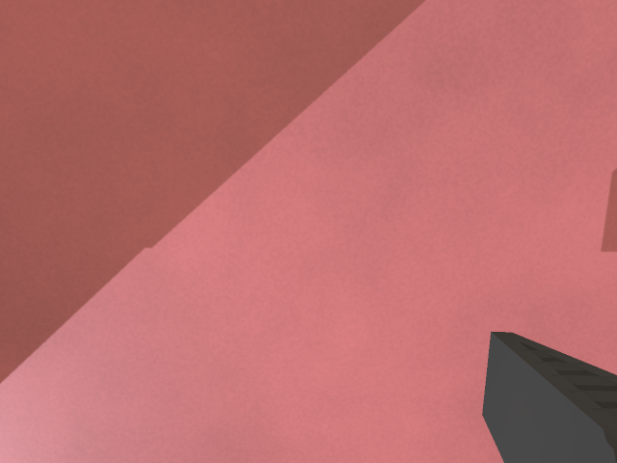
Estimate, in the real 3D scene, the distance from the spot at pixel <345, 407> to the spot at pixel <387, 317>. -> ~0.023 metres.
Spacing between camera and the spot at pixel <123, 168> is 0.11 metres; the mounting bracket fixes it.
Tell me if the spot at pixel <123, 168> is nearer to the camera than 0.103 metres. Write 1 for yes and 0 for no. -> 0
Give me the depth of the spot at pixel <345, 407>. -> ~0.121 metres.
